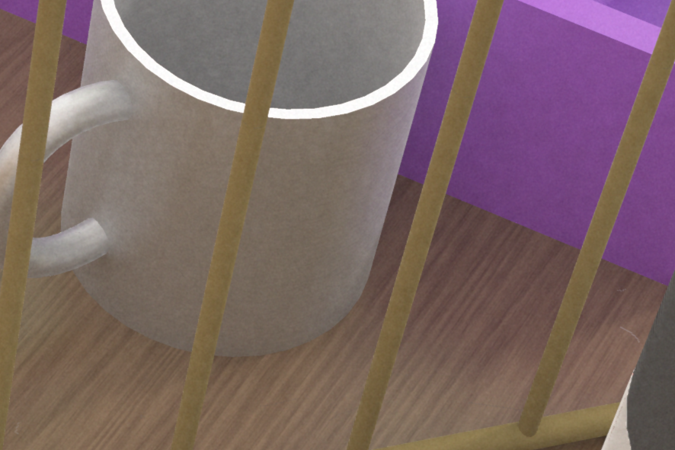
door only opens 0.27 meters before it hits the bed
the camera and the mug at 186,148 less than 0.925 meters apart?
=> Yes
